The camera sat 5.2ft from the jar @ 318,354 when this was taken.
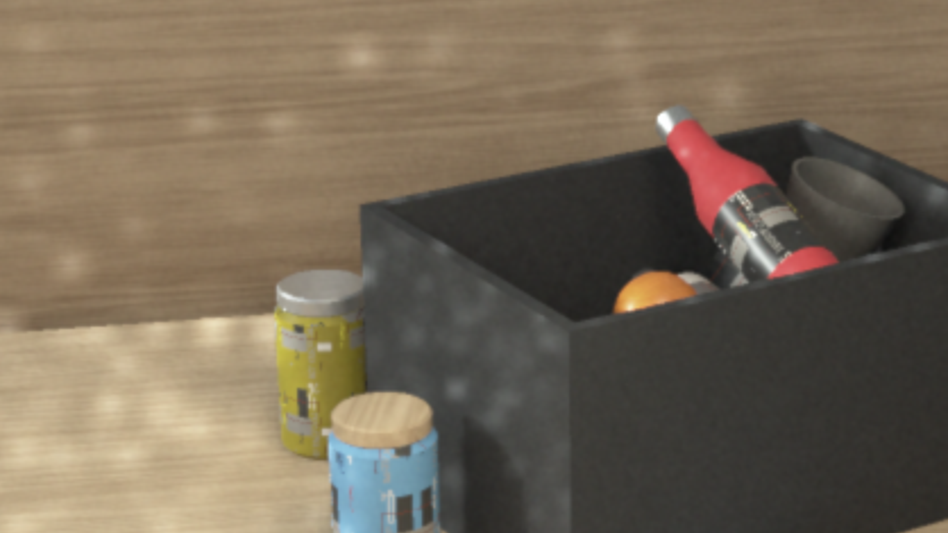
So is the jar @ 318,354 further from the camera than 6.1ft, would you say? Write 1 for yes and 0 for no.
0

